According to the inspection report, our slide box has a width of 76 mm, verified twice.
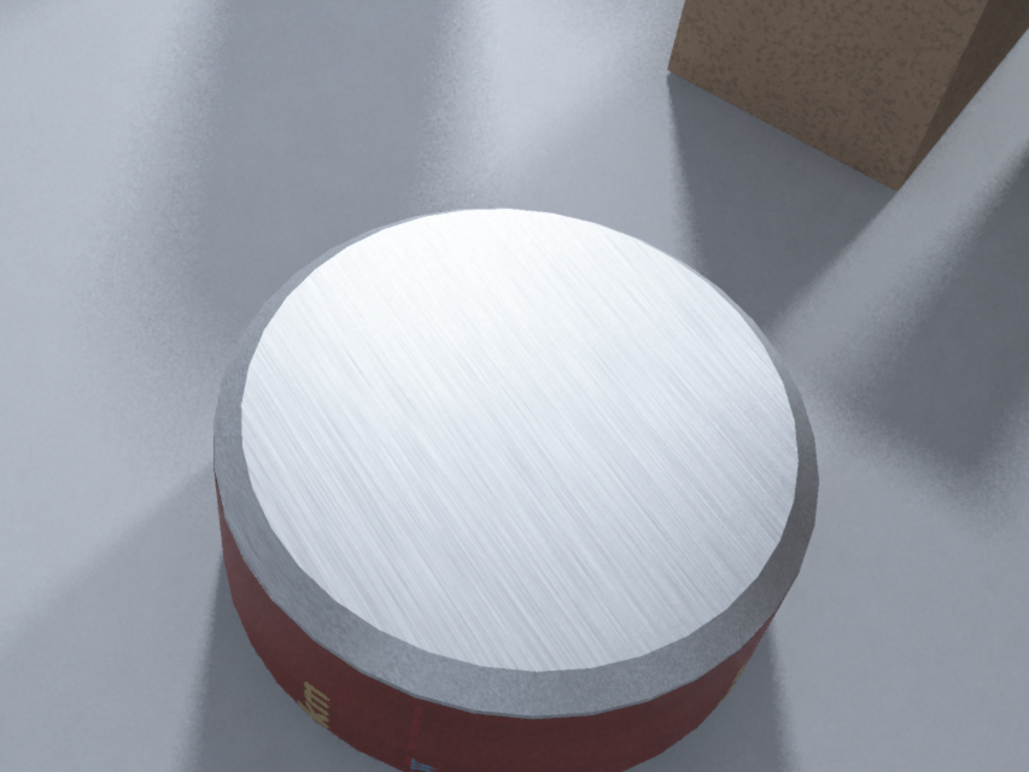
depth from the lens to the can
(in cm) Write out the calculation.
True span ≈ 8.2 cm
Opposite edges: (237, 346), (758, 642)
Span in the image = sqrt((758 - 237)^2 + (642 - 346)^2) = 599 px
Focal length ≈ 1400 px
Depth = focal length * true span / span in the image = 1400 * 8.2 / 599 = 19.2 cm
